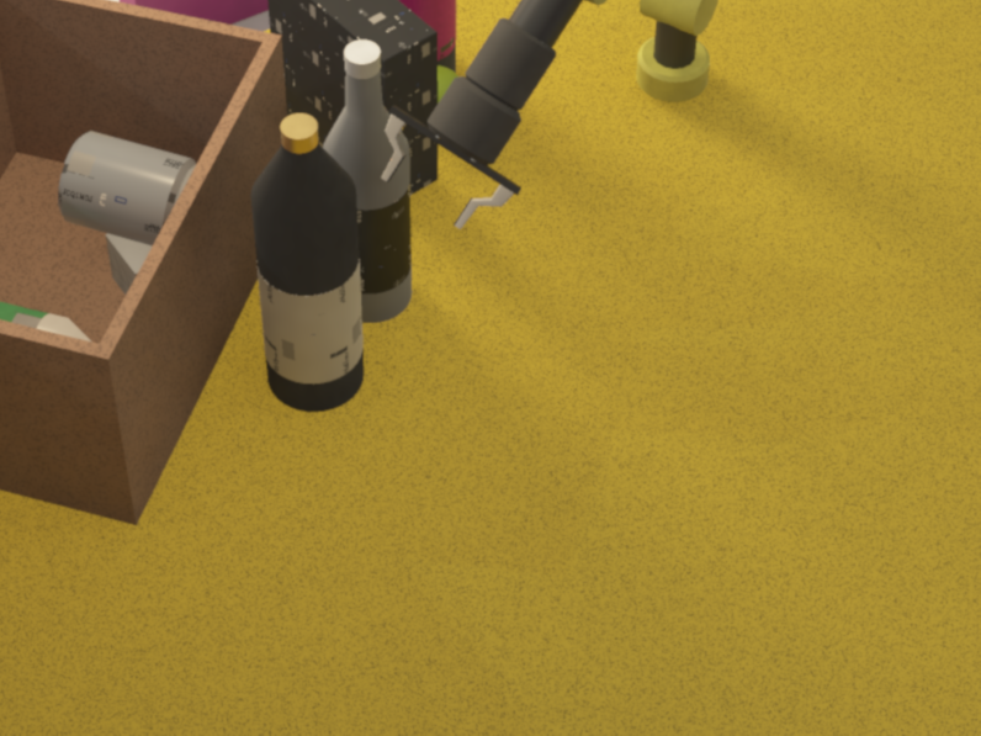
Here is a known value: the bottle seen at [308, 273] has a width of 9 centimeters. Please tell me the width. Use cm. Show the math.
True size = 9.0 cm (your figure)
So the width is 9.0 cm.
